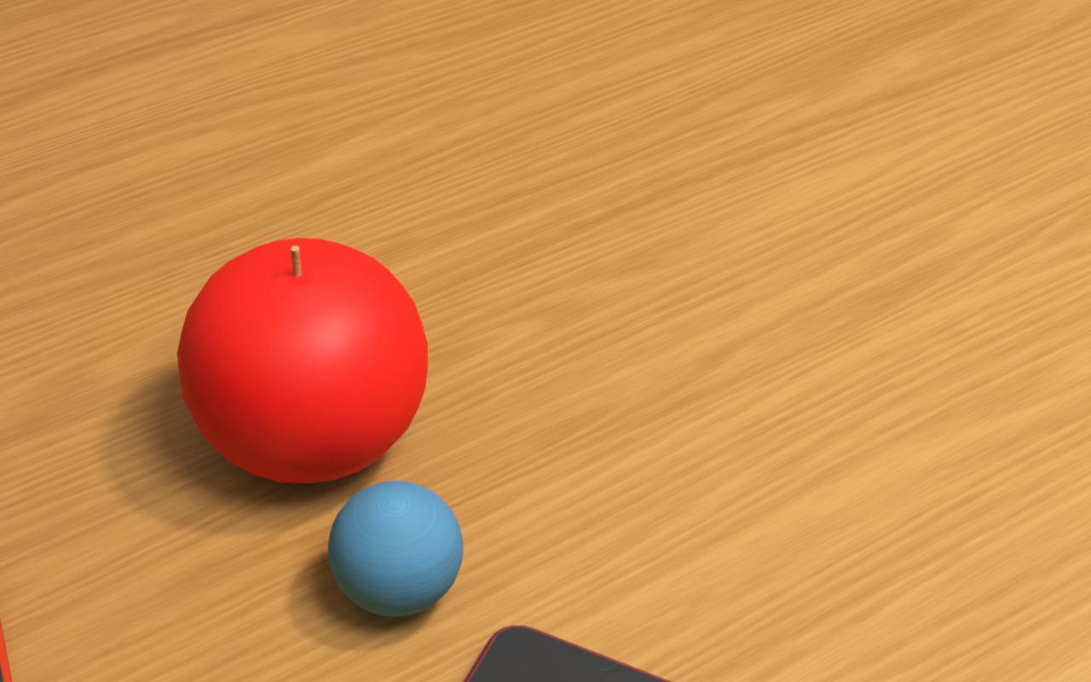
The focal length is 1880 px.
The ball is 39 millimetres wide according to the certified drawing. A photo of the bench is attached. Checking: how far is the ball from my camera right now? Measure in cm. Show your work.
Physical span = 3.9 cm (as stated)
Opposite edges: (328, 548), (462, 548)
Apparent span = 462 − 328 = 134 px
Depth = focal length × physical span ÷ apparent span = 1880 × 3.9 ÷ 134 = 54.7 cm
